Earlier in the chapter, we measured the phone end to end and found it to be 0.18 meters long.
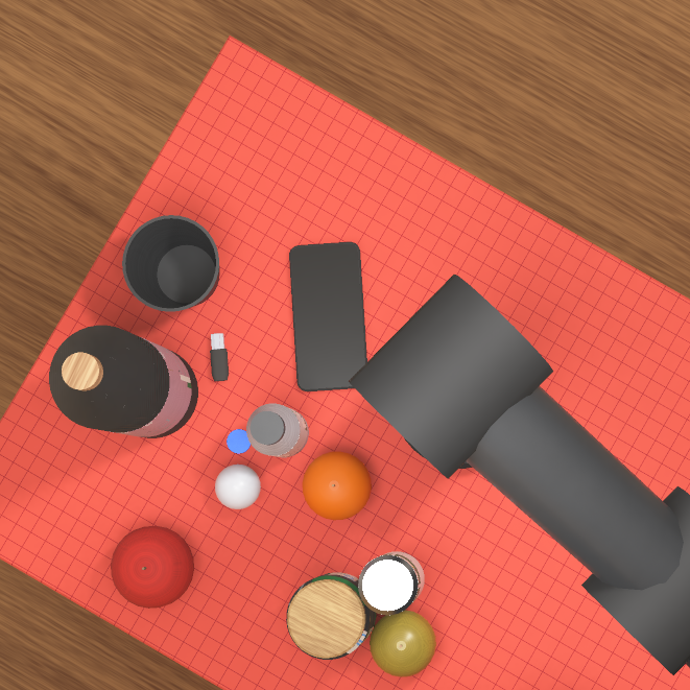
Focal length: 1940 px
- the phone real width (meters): 0.09
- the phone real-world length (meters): 0.18
